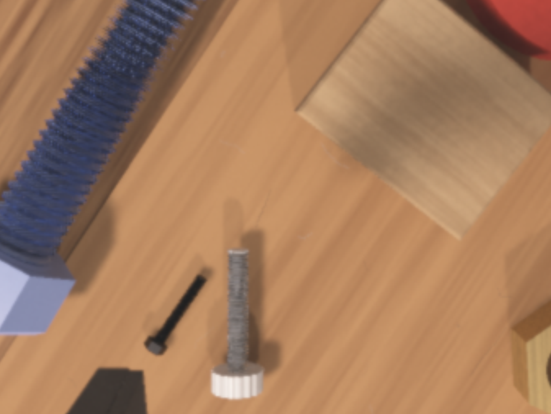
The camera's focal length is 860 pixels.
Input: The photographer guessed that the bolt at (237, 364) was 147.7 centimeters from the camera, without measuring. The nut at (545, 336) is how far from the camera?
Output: 19.5 centimeters
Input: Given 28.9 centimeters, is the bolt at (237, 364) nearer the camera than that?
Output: Yes
